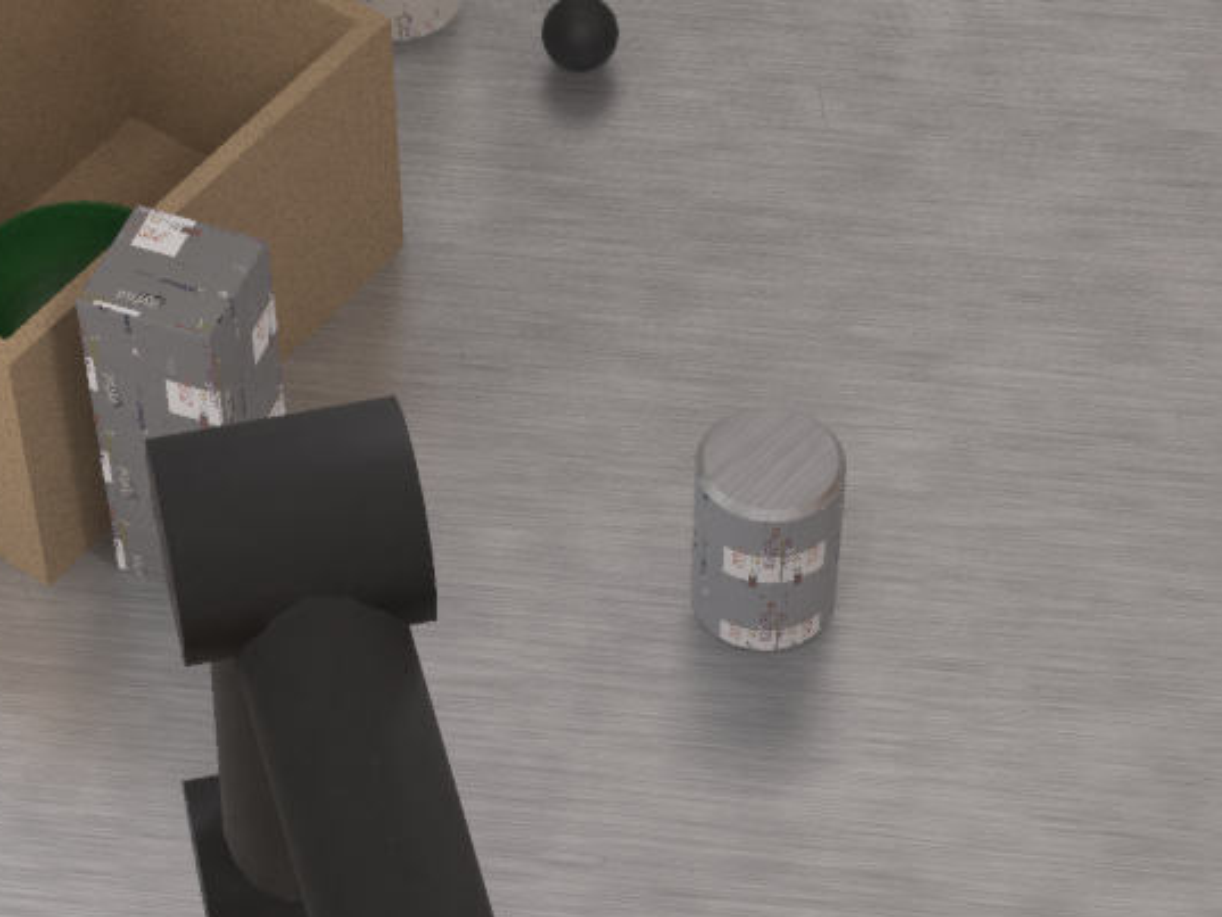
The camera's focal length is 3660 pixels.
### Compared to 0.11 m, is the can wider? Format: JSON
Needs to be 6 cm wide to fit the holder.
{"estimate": false}

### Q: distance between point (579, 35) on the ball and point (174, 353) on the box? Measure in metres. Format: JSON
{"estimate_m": 0.45}

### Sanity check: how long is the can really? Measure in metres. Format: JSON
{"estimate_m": 0.13}

